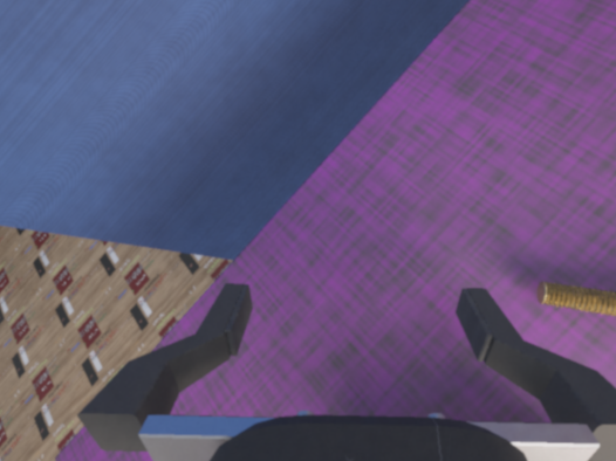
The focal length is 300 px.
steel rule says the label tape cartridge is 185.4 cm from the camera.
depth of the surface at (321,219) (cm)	20.5
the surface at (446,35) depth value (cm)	19.6
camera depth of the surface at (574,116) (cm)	15.8
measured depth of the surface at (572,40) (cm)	16.5
